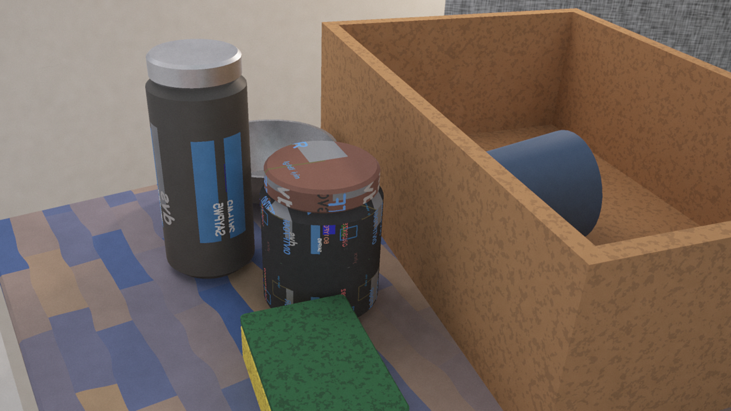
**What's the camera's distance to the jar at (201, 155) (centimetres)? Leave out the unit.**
41

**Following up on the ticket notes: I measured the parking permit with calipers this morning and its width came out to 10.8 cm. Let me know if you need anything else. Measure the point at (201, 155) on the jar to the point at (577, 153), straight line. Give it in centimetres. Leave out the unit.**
25.2

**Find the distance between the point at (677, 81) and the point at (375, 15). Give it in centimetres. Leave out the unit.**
58.7

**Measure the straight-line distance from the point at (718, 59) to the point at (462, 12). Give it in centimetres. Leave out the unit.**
107.5

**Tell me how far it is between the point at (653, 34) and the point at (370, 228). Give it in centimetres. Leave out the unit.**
274.9

